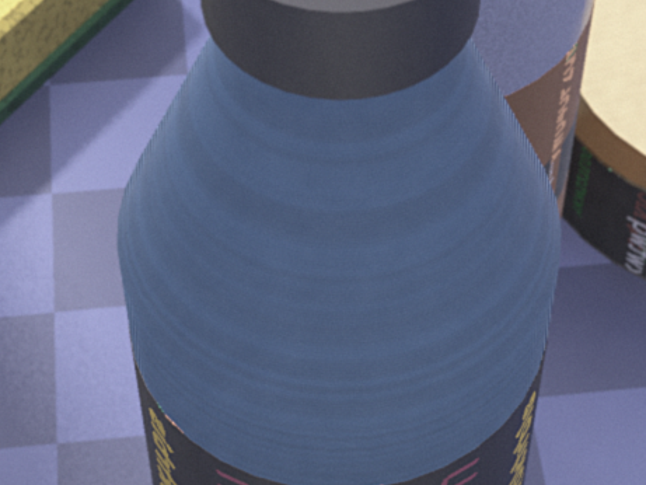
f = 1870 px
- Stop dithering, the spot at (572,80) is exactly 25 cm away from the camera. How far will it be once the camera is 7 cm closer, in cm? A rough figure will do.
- That comes to 18 cm.
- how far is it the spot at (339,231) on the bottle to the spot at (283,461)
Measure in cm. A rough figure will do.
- I get 3 cm.
